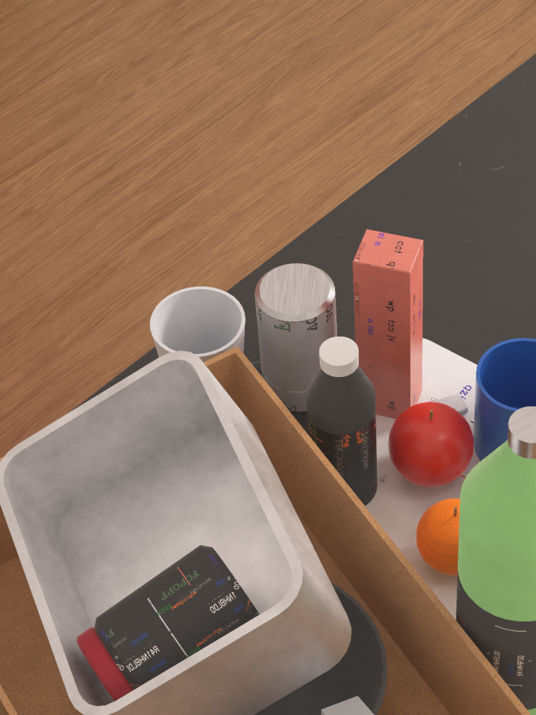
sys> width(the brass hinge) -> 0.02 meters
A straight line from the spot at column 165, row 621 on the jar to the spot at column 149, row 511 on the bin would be 0.2 meters long.
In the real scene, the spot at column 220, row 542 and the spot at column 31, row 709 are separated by 0.2 meters, point to point.
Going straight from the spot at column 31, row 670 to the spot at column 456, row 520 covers 0.3 meters.
